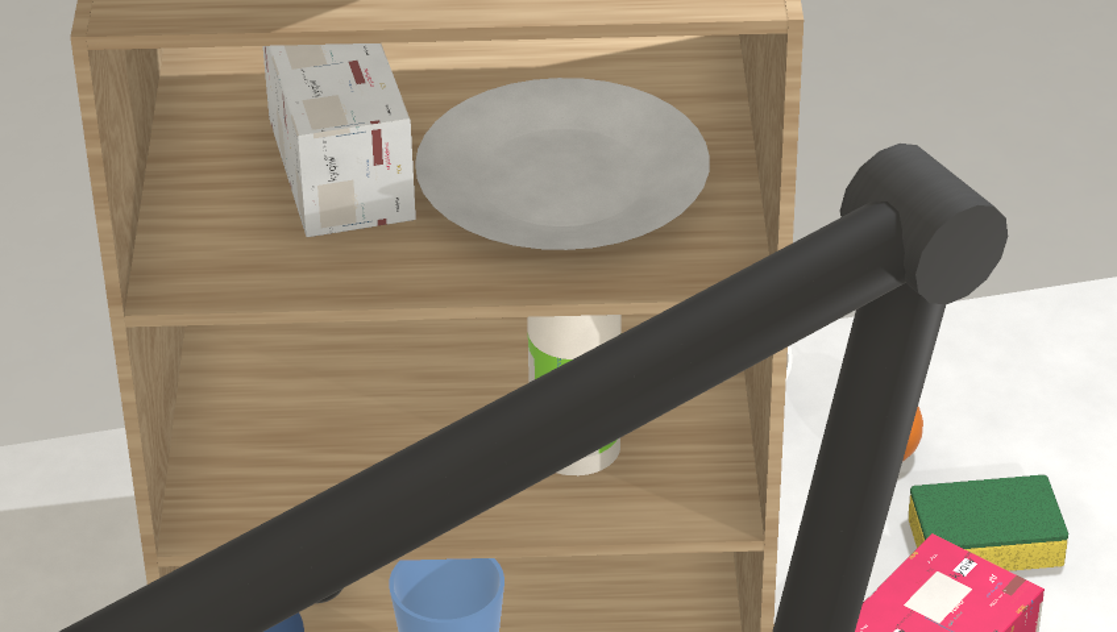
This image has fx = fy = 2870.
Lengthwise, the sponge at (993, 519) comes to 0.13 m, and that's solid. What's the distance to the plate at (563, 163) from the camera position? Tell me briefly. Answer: 2.14 m from the camera.
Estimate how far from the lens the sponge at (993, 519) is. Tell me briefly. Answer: 2.48 m from the camera.
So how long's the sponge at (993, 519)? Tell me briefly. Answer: It's 0.13 m long.
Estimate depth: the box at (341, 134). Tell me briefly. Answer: It's 2.03 m away.
